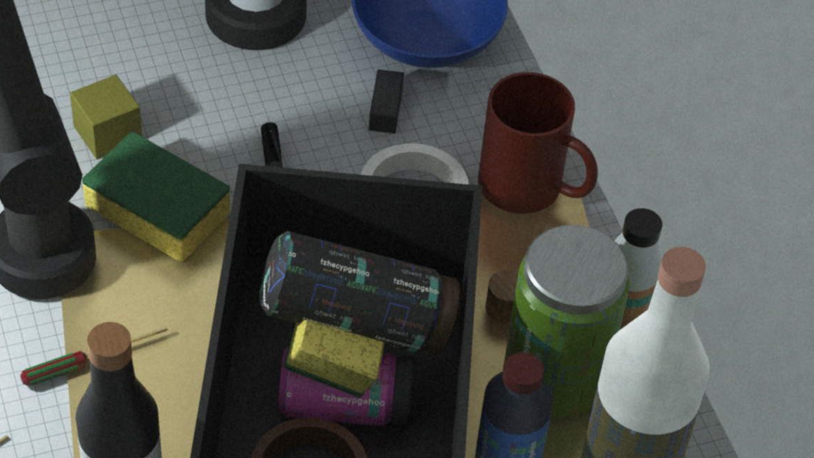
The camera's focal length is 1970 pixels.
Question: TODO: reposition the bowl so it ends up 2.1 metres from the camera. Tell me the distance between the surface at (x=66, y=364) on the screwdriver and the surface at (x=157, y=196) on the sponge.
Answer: Roughly 0.2 metres.

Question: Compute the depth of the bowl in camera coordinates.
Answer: About 1.9 metres from the camera.

